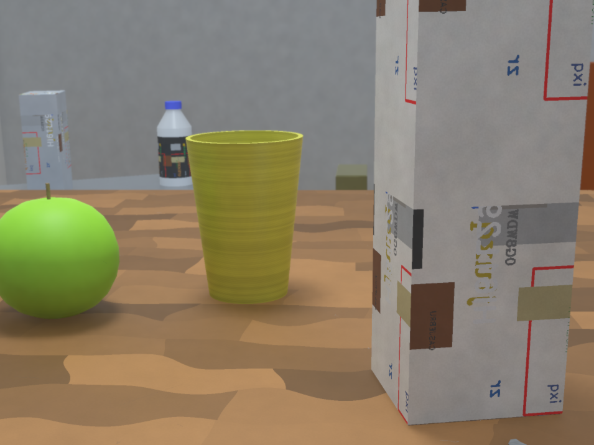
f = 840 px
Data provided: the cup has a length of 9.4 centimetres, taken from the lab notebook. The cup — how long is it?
9.4 centimetres
